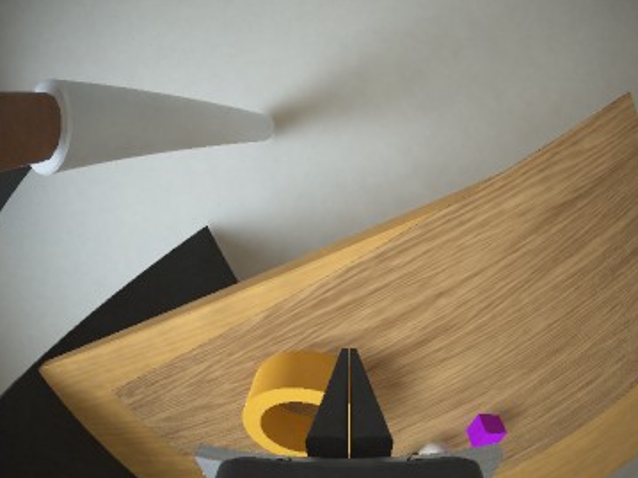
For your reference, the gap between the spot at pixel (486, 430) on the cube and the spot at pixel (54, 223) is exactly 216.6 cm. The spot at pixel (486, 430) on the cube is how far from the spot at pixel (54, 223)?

216.6 cm

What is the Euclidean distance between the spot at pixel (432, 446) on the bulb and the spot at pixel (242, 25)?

around 145.4 cm

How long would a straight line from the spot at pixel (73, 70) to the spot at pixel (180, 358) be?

around 173.8 cm

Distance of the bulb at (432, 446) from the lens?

around 35.7 cm

